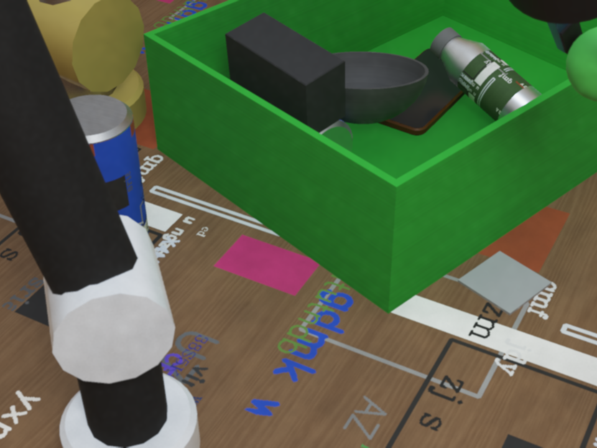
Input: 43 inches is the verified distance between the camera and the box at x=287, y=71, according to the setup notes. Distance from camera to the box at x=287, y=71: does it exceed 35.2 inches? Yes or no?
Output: yes
